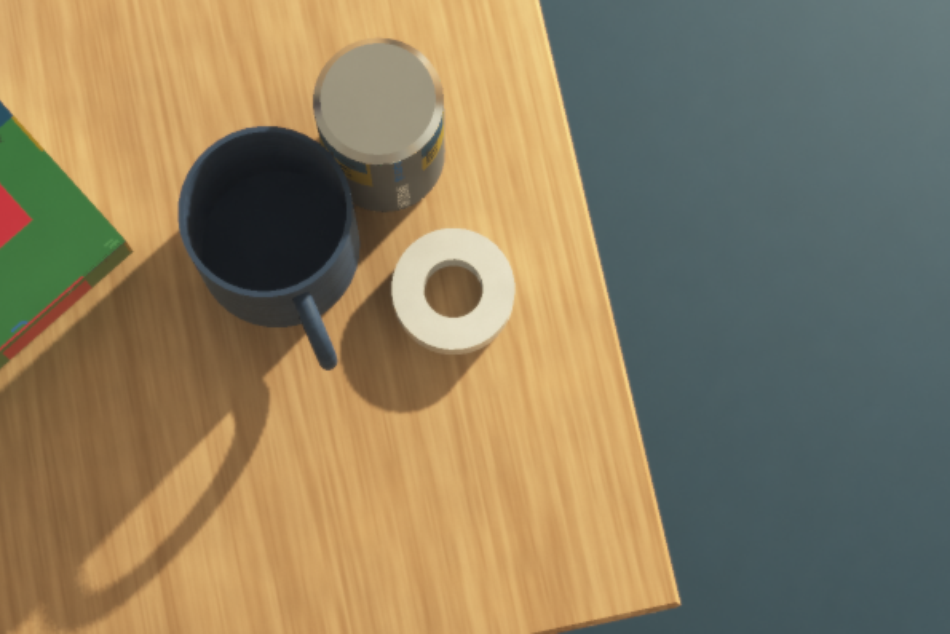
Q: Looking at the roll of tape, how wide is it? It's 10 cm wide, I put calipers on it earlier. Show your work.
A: True size ≈ 10.0 cm (as stated)
Answer: 10.0 cm
